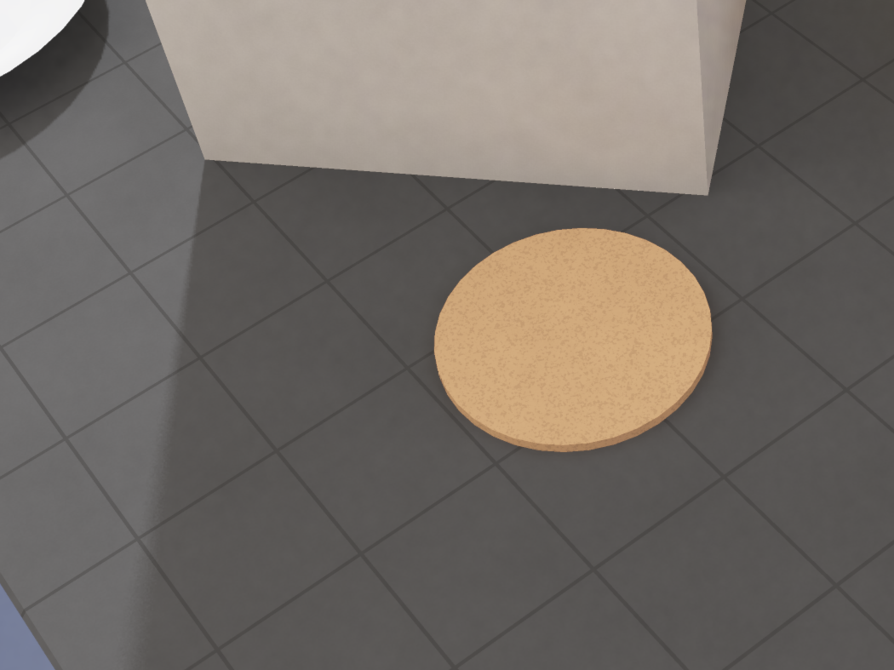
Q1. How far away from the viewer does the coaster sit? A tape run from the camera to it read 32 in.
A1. 32 in

